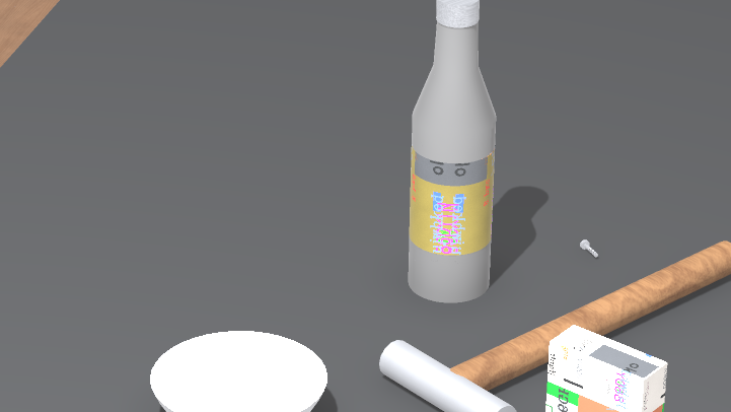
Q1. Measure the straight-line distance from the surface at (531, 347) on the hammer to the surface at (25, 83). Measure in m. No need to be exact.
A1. 0.6

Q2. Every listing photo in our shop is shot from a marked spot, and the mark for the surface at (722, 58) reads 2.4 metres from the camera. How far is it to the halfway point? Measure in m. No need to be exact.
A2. 1.2

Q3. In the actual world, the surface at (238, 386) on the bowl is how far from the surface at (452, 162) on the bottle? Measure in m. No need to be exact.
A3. 0.2

